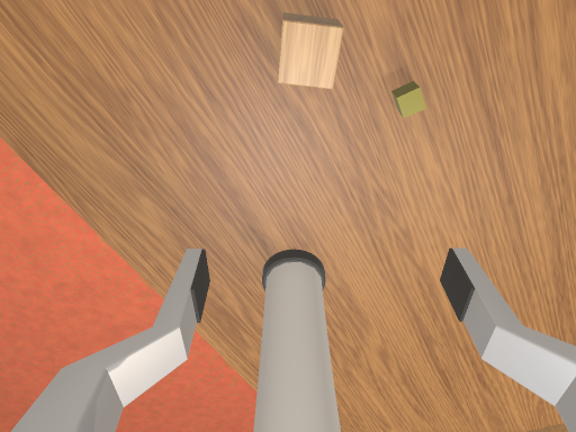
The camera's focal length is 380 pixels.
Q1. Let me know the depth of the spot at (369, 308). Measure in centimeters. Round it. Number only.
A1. 59

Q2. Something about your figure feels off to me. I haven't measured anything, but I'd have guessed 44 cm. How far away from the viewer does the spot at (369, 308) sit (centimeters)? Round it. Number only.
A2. 59

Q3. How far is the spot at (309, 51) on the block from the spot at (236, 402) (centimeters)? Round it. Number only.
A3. 247

